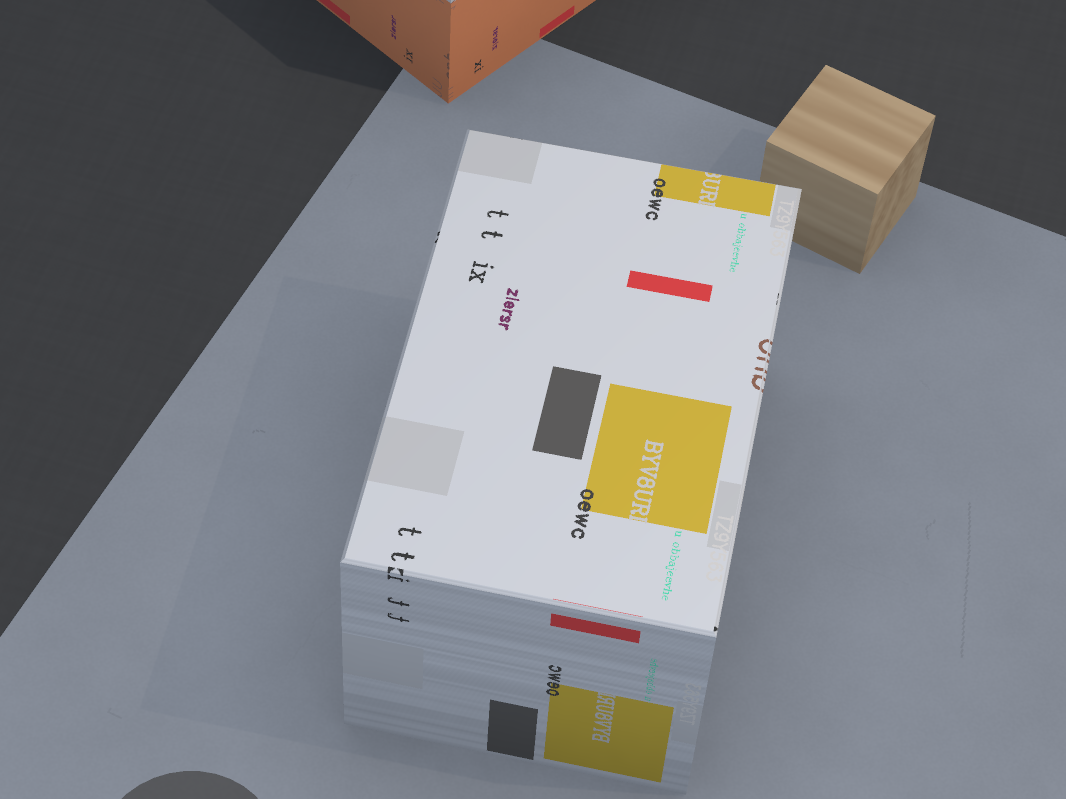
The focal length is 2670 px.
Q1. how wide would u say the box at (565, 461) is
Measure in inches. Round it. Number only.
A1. 3

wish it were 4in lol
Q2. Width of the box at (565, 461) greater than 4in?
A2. no

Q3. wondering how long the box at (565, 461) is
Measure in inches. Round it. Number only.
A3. 5

